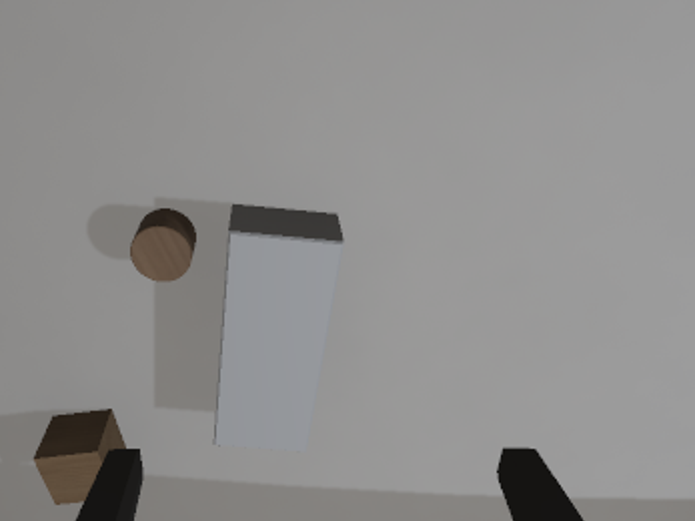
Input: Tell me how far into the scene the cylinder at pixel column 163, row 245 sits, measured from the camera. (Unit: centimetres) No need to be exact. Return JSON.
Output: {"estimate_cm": 27}
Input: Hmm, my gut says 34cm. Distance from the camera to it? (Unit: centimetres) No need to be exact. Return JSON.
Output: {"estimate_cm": 27}
